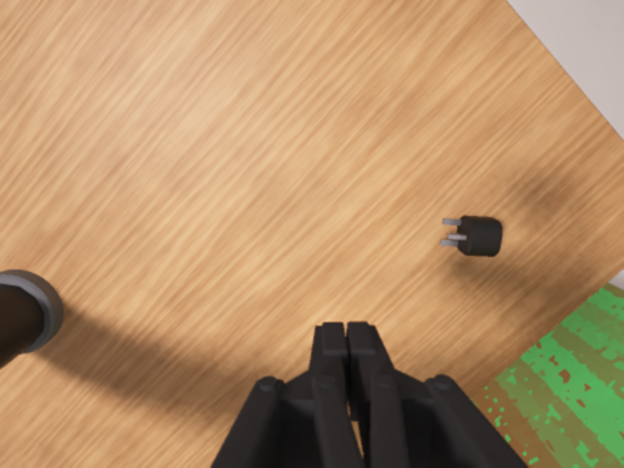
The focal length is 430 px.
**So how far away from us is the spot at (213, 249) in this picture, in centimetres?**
Approximately 44.8 centimetres.

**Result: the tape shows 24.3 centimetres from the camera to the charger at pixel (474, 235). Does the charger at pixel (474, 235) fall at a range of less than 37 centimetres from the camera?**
Yes.

